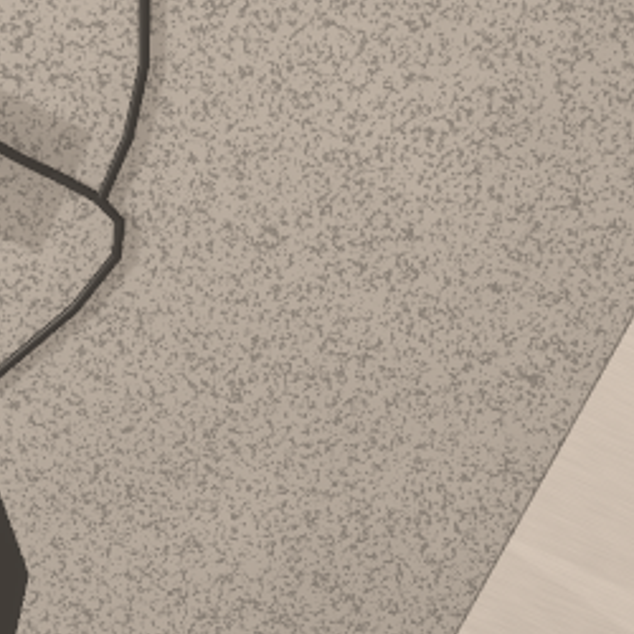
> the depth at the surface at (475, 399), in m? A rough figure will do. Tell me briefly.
0.36 m or so.
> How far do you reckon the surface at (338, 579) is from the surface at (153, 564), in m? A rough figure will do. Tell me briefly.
Around 0.07 m.
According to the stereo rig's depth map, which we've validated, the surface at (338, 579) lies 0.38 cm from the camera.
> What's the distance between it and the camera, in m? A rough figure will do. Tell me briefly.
I think there's been a mix-up: it looks like 0.38 m, not 0.38 cm.
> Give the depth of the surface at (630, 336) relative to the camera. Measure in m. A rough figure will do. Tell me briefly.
The camera is 1.29 m from the surface at (630, 336).
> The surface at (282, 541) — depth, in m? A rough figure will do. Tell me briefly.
0.38 m or so.
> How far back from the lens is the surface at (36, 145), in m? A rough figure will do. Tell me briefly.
The depth is 0.34 m.
